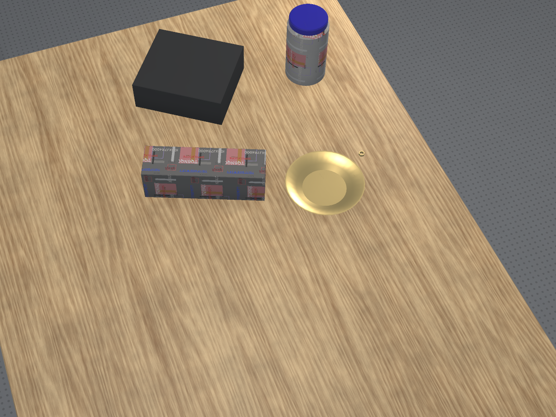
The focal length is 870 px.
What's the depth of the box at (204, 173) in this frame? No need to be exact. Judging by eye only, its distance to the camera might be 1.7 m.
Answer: 1.5 m
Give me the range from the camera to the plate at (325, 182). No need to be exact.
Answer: 1.6 m
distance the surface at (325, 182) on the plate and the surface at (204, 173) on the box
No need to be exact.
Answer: 0.2 m
